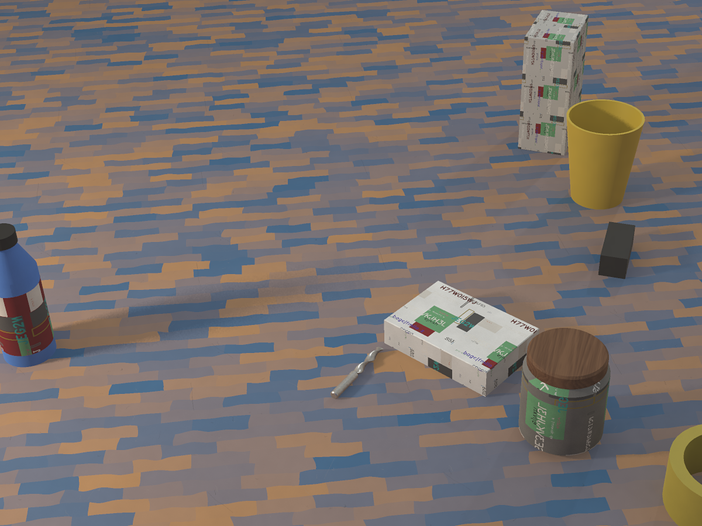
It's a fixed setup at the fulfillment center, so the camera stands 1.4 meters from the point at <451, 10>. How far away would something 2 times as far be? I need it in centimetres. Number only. 280
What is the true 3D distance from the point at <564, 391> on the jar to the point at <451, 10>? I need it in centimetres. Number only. 78.6
